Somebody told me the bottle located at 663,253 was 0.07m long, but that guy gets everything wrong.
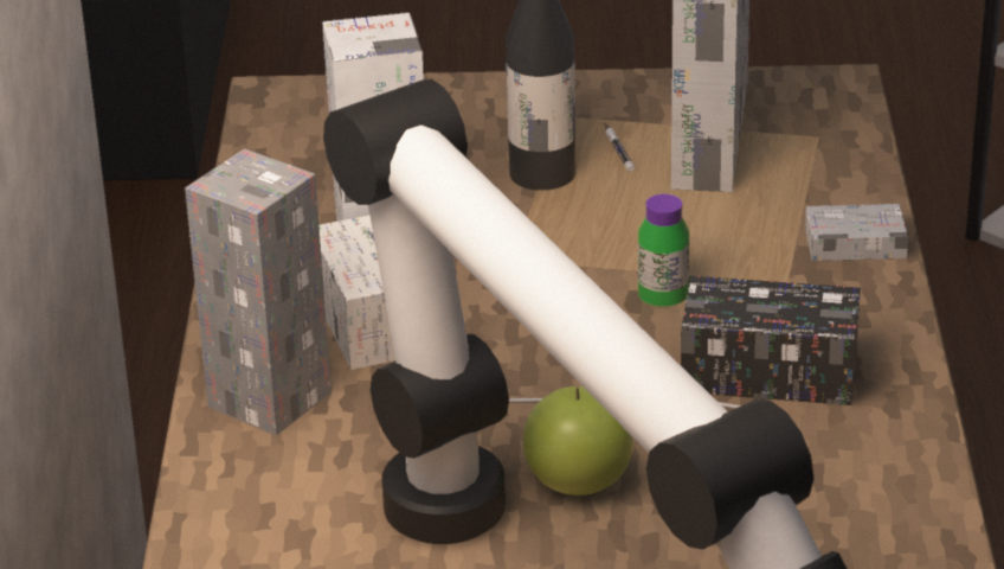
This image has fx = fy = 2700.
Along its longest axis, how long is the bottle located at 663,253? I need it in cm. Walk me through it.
Depth ≈ 223.1 cm
Endpoints: (664, 195), (664, 306)
Size in pixels = 306 - 195 = 111 px
True size = depth · size in pixels / focal length = 223.1 · 111 / 2700 = 9.2 cm
